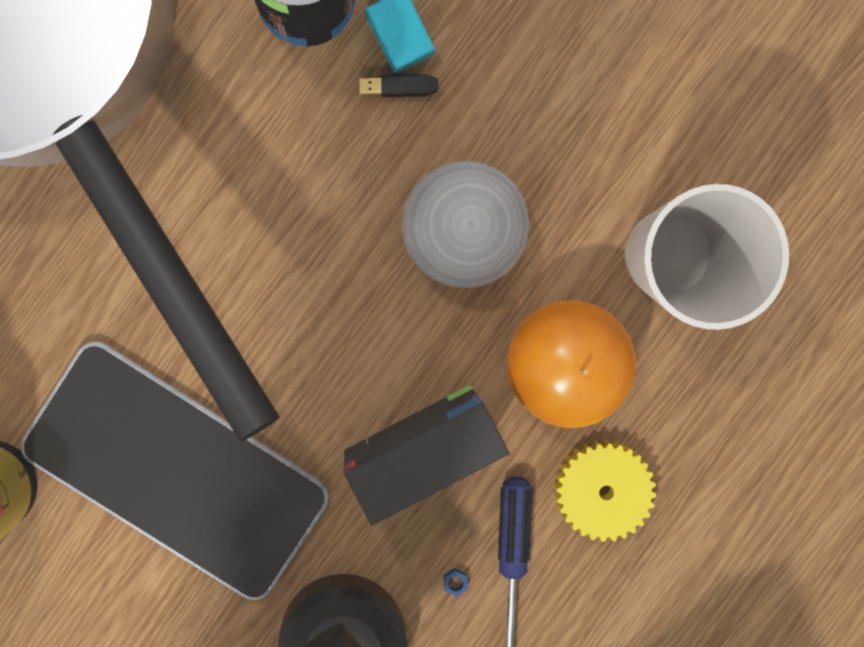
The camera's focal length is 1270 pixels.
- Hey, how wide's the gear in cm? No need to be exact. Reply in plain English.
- For the gear, the width is 5 cm.
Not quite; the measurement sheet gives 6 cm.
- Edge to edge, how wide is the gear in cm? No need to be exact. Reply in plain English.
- The gear has a width of 6 cm.
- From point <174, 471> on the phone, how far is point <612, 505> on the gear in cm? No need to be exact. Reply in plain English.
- A string stretched from point <174, 471> on the phone to point <612, 505> on the gear would measure 28 cm.
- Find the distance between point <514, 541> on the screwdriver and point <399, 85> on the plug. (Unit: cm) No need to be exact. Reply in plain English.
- Between point <514, 541> on the screwdriver and point <399, 85> on the plug, the distance is 30 cm.
